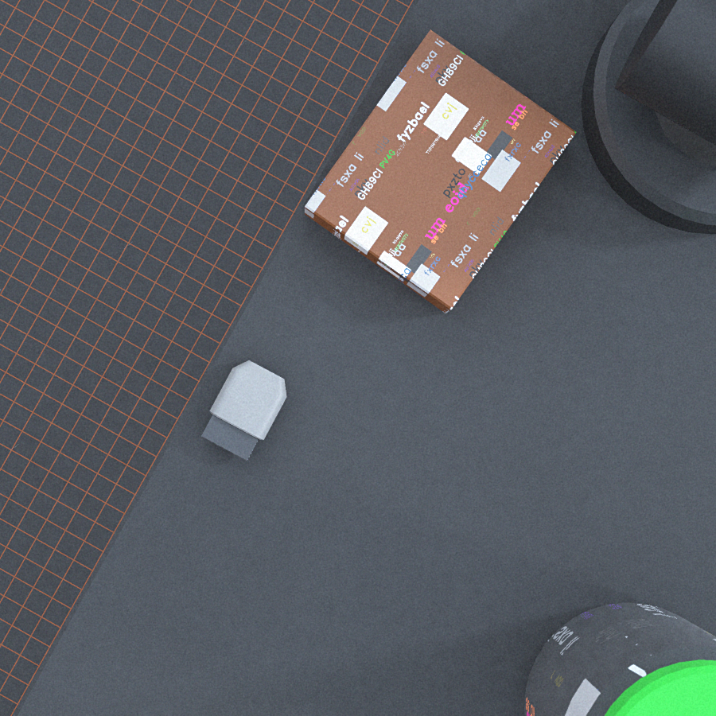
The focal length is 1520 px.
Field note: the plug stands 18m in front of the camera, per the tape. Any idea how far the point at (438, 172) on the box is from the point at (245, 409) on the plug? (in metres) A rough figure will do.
0.12m

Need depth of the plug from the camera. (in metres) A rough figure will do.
I think there's been a mix-up: it looks like 0.62m, not 18m.

